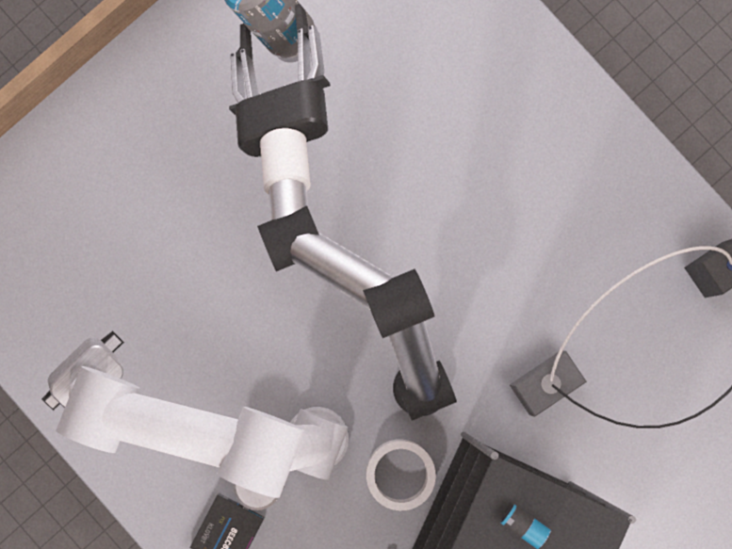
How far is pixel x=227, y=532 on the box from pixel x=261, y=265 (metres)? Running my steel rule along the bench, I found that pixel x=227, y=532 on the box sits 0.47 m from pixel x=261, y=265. 0.47 metres
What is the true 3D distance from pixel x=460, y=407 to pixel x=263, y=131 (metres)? 0.67 metres
